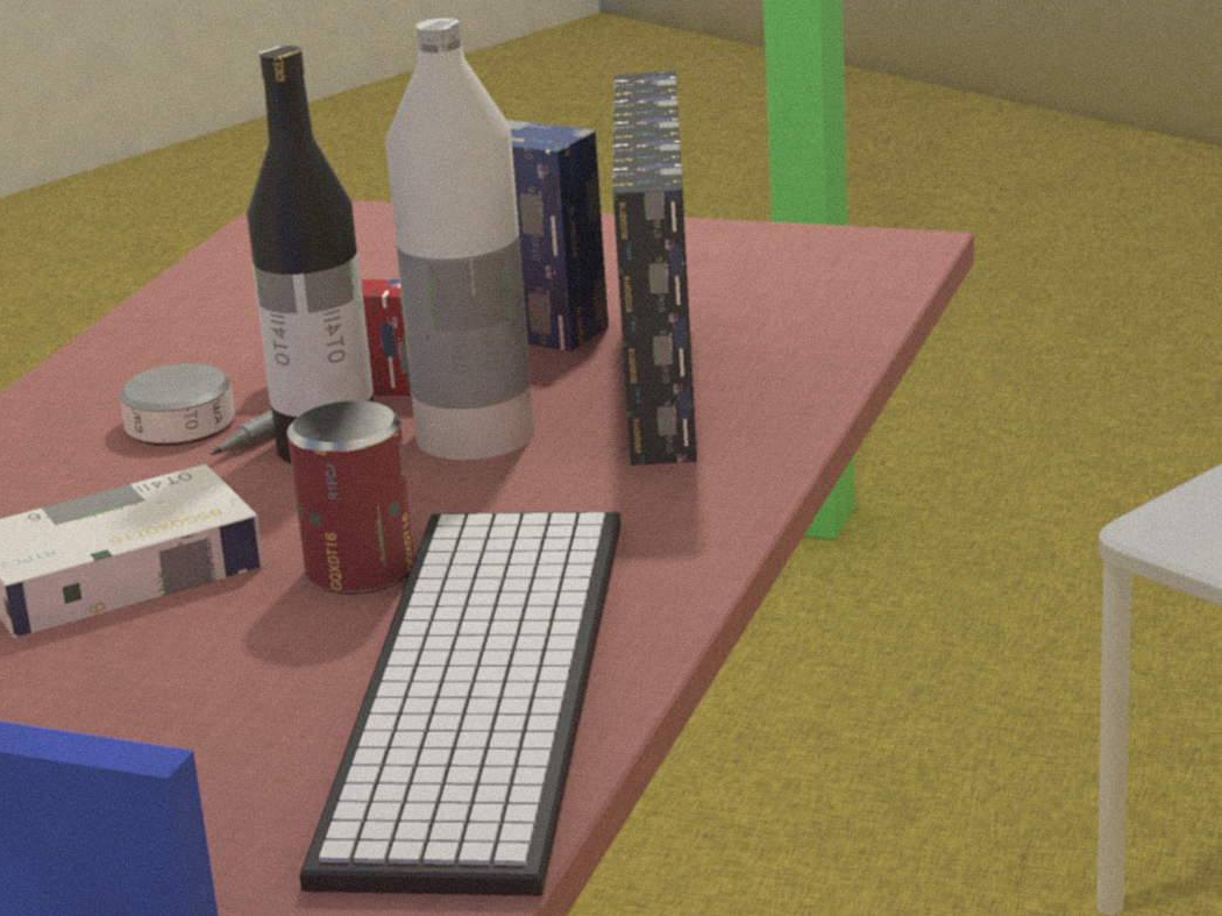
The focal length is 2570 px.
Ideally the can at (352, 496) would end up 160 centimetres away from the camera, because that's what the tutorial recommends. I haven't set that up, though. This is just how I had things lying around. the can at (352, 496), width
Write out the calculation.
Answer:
Distance from the camera ≈ 166.5 cm
Edges: (297, 504), (407, 490)
Size in pixels = sqrt((407 - 297)^2 + (504 - 490)^2) = 111 px
True size = distance from the camera * size in pixels / focal length = 166.5 * 111 / 2570 = 7.2 cm
